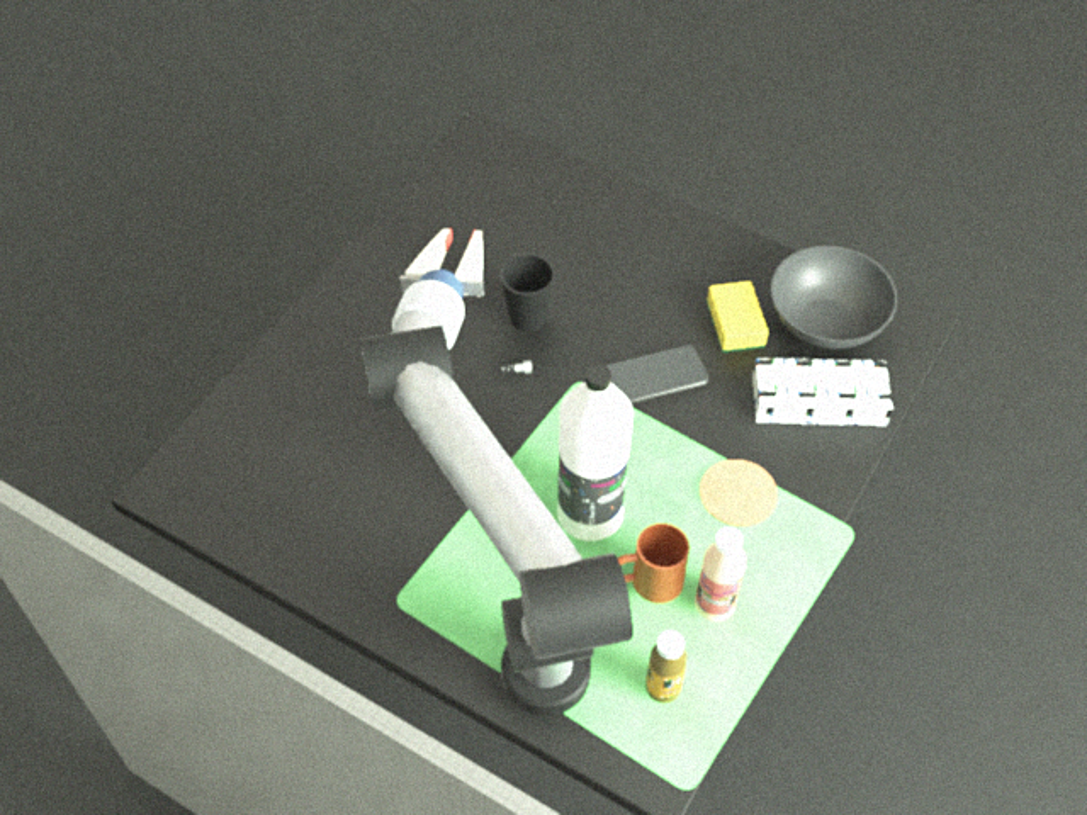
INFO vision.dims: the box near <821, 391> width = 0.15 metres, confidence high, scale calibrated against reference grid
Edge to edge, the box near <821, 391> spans 0.15 metres.
